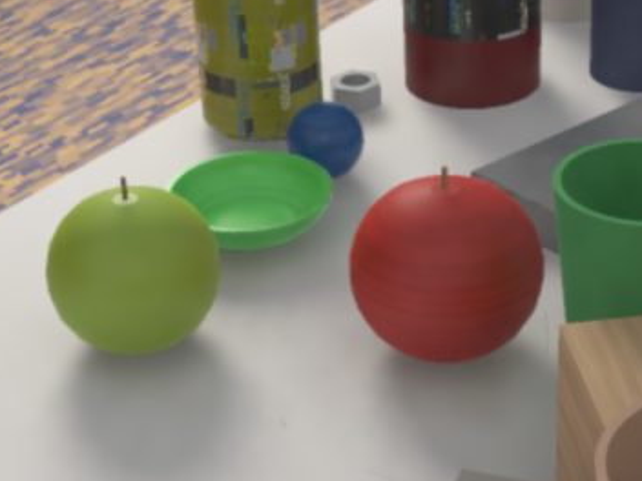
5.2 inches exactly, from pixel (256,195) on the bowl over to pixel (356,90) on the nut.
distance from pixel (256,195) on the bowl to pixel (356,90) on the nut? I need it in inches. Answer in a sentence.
The direct distance between pixel (256,195) on the bowl and pixel (356,90) on the nut works out to 5.2 inches.
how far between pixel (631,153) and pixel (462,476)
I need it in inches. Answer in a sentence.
The straight-line distance between pixel (631,153) and pixel (462,476) is 7 inches.
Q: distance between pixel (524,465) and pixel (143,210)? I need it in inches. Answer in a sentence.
Going straight from pixel (524,465) to pixel (143,210) covers 8.6 inches.
